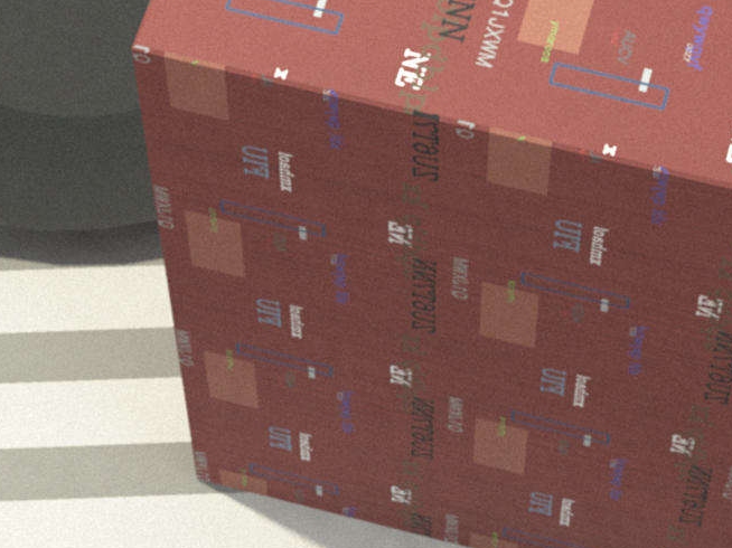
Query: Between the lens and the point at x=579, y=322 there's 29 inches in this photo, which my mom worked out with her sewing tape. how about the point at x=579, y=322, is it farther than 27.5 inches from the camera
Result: yes
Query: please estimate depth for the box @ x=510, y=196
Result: It's 27.2 inches away.
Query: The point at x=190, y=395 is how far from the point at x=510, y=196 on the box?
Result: 7.2 inches
